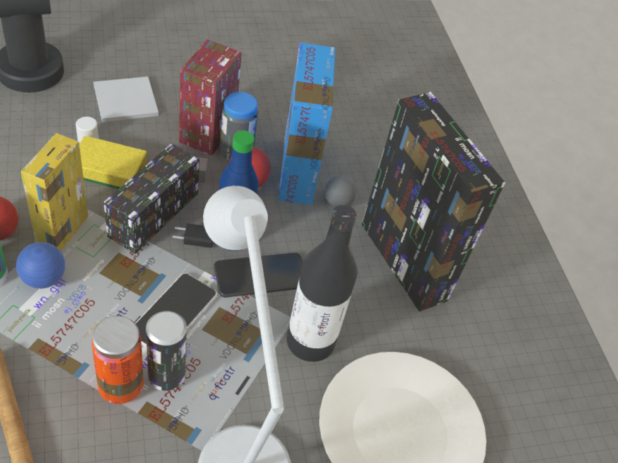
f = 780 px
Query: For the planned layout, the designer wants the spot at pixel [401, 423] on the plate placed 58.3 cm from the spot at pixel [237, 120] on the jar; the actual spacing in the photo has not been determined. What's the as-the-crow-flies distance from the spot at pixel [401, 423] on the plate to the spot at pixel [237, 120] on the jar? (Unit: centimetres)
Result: 57.4
